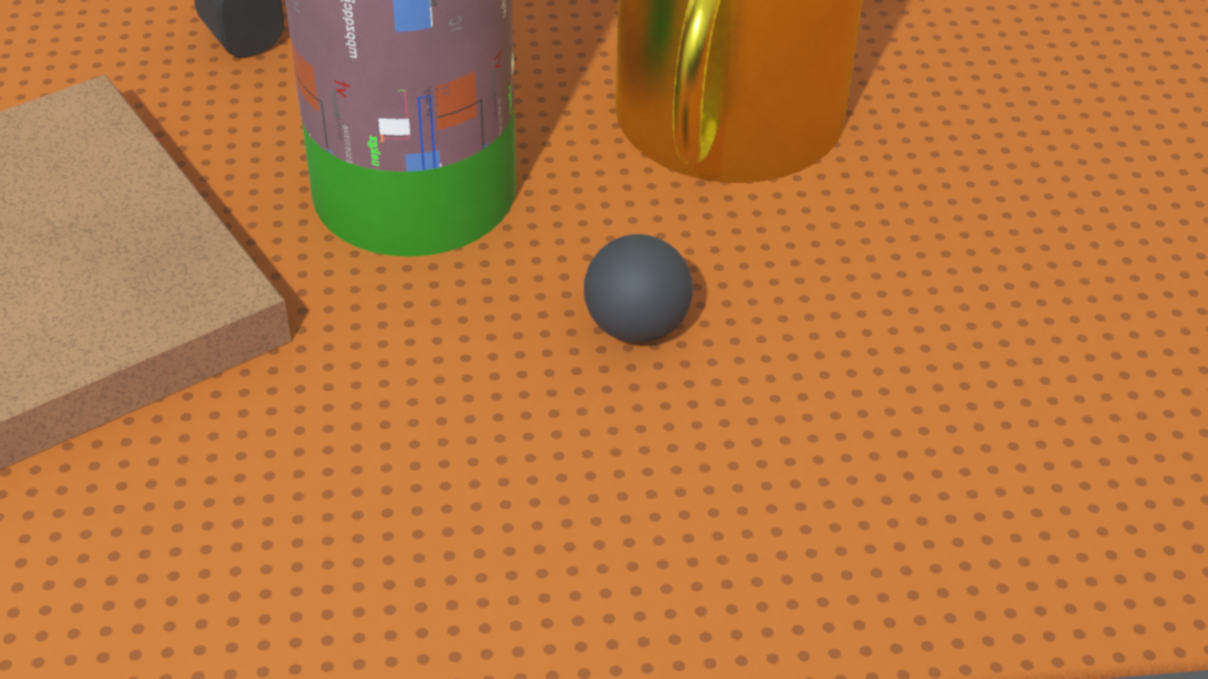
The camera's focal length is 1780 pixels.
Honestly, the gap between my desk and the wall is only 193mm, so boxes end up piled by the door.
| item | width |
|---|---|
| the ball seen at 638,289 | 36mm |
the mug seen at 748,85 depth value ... 635mm
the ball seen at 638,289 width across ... 36mm
